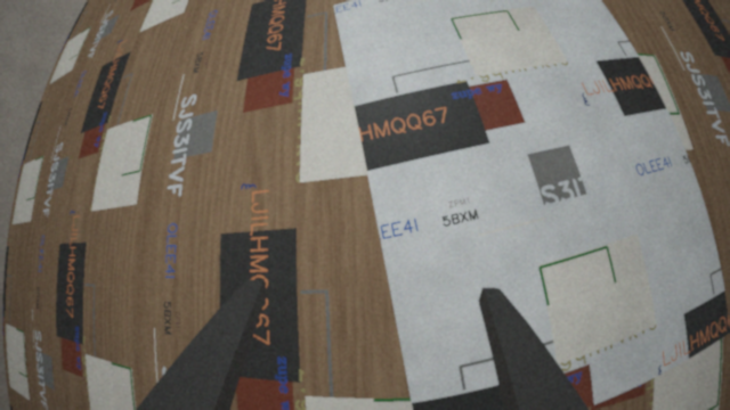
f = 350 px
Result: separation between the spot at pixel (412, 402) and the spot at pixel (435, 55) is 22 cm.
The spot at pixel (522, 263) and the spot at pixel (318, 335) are 12.2 cm apart.
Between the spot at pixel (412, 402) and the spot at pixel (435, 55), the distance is 22 cm.
